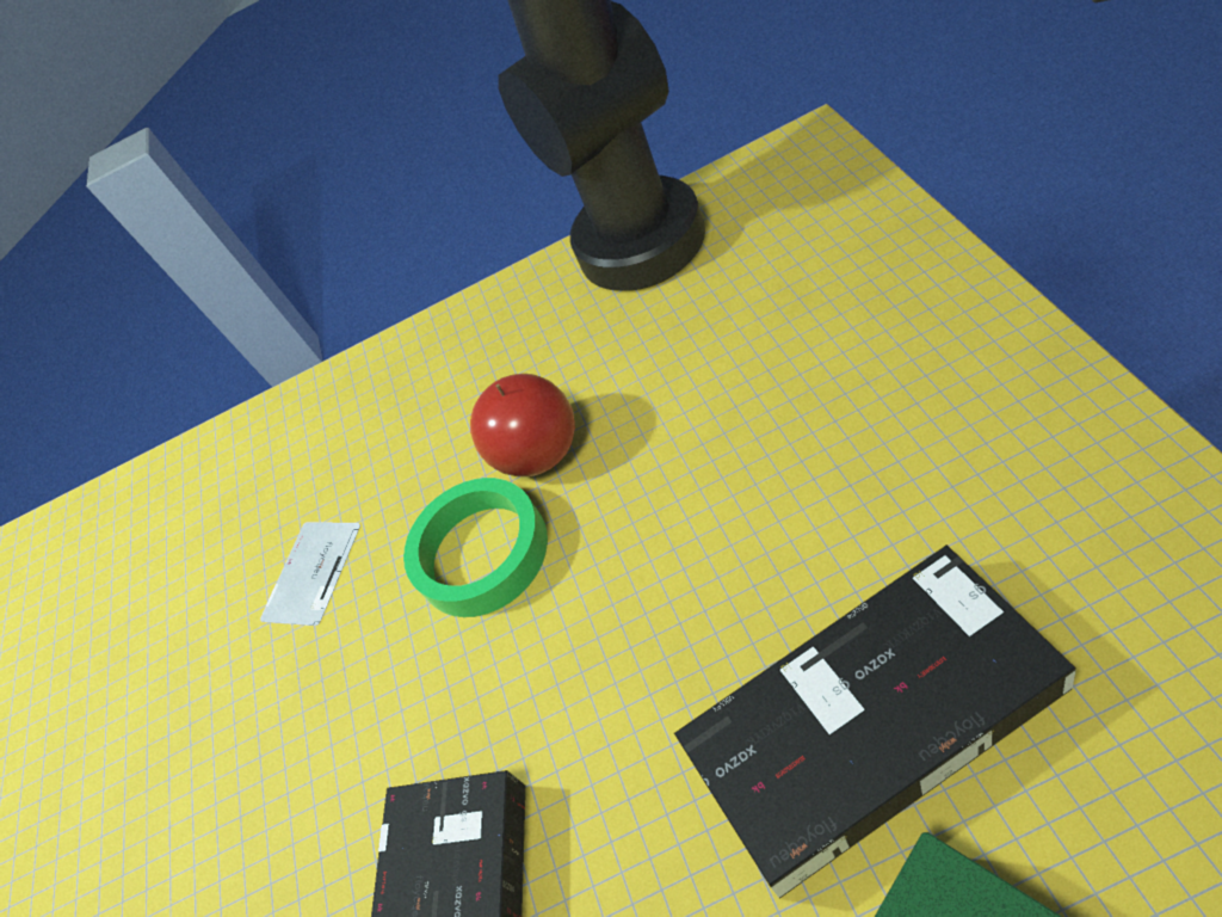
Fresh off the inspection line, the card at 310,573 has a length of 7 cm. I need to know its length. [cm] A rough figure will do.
7 cm.
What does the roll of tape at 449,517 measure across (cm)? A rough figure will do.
8 cm.
